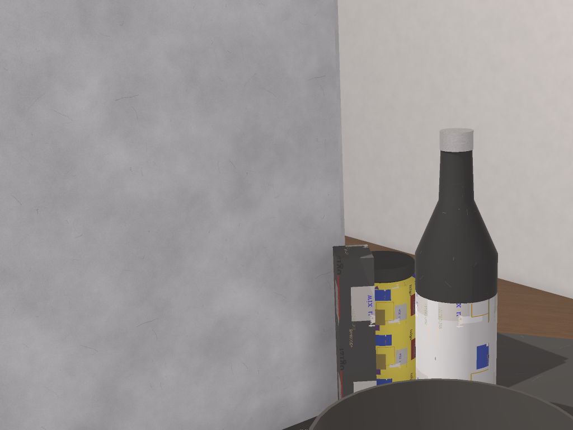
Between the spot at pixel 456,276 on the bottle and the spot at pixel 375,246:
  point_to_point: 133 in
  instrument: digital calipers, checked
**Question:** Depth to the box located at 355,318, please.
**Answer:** 29.7 in.

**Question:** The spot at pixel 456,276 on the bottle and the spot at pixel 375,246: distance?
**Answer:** 133 in.

